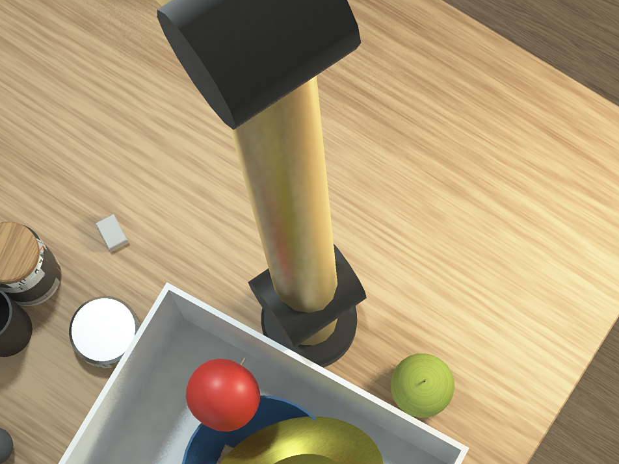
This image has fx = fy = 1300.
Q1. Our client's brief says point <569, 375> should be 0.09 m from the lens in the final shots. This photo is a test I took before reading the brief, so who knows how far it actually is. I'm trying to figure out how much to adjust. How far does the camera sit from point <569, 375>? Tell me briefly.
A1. Roughly 1.6 m.

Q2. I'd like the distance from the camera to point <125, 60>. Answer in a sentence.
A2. I'd say 1.71 m.

